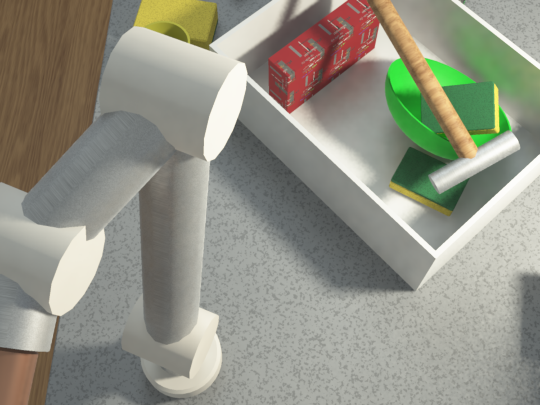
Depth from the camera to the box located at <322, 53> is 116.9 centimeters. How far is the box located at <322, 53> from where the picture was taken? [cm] 116.9 centimetres
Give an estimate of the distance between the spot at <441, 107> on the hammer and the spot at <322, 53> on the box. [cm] about 23 centimetres
